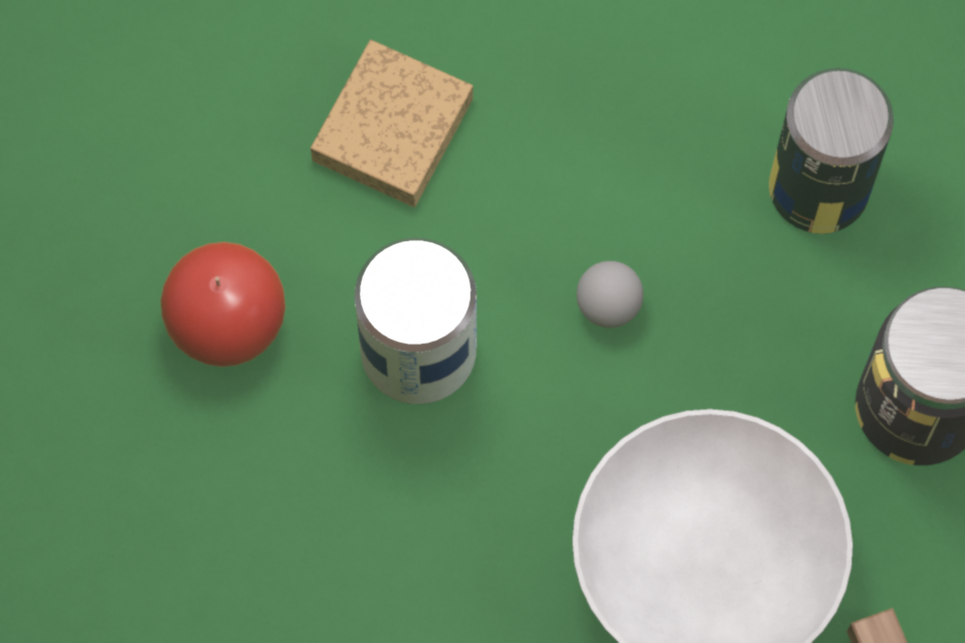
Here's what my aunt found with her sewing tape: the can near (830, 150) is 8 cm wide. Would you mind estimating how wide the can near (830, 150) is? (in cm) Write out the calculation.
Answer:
Physical span = 8.0 cm (as stated)
So the width is 8.0 cm.
